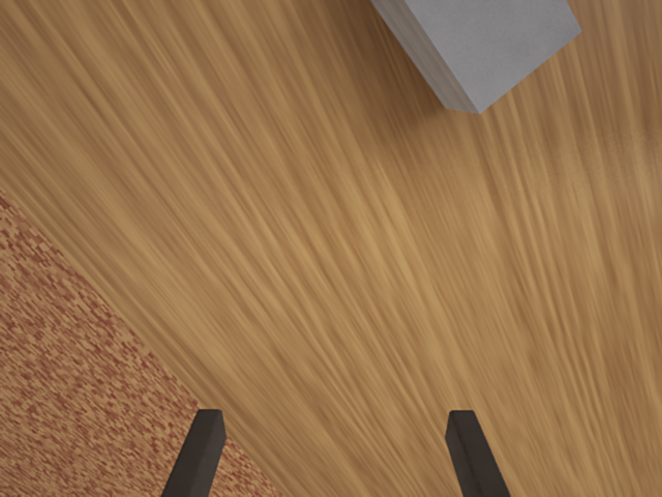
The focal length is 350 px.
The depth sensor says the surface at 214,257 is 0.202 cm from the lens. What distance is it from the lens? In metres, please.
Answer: 0.202 cm can't be right. It looks like about 0.202 metres.
